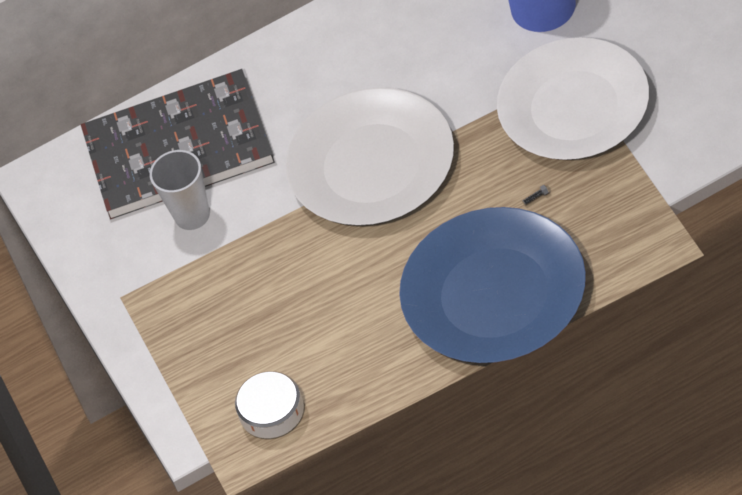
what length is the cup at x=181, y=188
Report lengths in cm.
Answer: 11
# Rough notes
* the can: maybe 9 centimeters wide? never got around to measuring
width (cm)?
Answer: 8
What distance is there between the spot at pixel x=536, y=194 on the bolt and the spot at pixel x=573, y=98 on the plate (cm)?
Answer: 17
